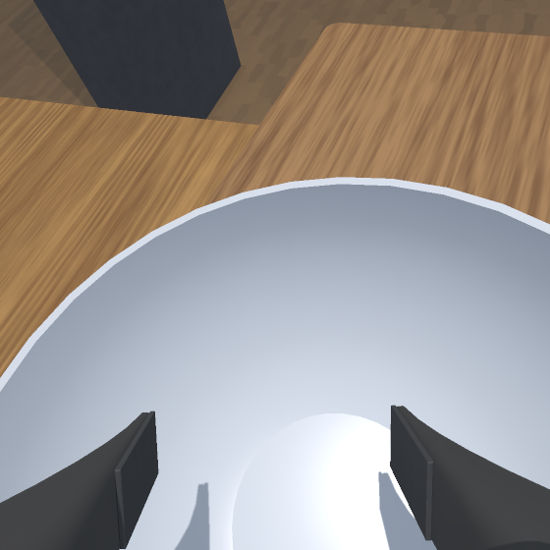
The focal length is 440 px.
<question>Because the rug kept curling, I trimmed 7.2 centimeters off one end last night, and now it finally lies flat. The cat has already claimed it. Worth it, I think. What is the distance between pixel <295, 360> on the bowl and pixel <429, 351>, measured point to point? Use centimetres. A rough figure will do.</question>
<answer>5 centimeters.</answer>
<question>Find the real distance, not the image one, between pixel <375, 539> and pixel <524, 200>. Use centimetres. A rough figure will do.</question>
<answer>16 centimeters.</answer>
